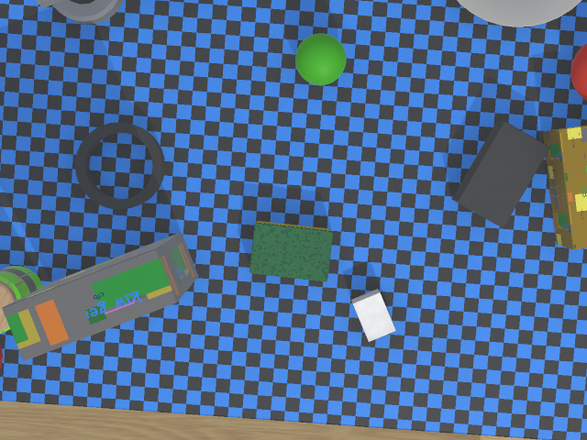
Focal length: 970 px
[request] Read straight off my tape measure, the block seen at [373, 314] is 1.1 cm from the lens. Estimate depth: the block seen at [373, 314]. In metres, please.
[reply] That 1.1 cm doesn't fit this picture. I'd estimate 1.096 m.
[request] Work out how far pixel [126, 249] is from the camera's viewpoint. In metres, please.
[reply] approx. 1.122 m
